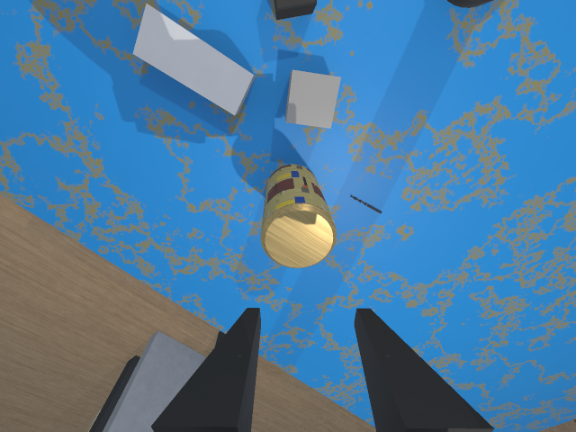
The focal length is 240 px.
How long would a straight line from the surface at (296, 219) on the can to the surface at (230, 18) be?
Around 8 in
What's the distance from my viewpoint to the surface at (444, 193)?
Around 12.8 in
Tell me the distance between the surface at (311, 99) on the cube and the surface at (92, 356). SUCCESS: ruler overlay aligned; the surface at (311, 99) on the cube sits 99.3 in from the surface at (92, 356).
99.3 in
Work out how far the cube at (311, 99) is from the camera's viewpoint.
Around 9.6 in
